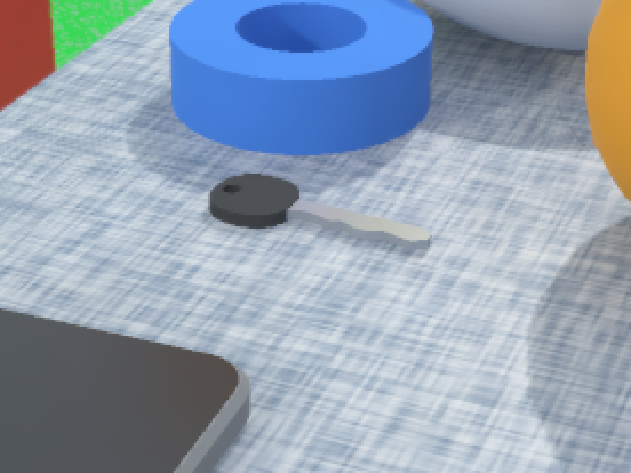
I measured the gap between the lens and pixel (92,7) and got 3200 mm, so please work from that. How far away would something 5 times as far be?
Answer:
16000 mm
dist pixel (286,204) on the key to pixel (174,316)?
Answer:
53 mm
